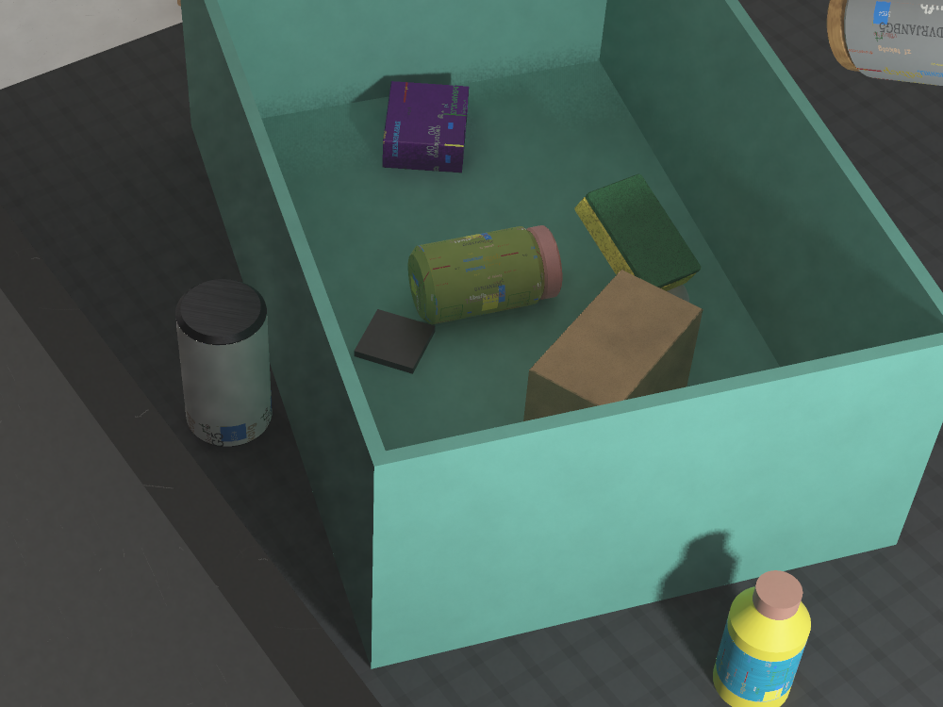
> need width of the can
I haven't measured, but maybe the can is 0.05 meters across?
Somewhere near 0.06 meters.
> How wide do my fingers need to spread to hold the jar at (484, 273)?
About 0.06 meters.
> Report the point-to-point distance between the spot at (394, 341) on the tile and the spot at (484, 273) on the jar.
I get 0.09 meters.
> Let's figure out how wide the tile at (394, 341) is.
Maybe 0.05 meters.
